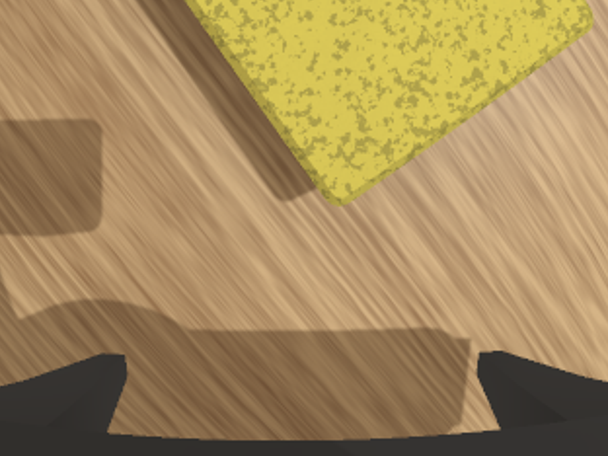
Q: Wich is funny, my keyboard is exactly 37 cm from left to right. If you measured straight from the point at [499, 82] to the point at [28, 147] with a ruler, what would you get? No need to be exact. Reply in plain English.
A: The direct distance between the point at [499, 82] and the point at [28, 147] works out to 12 cm.
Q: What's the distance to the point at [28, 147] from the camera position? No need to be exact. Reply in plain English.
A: The camera is separated from the point at [28, 147] by 15 cm.
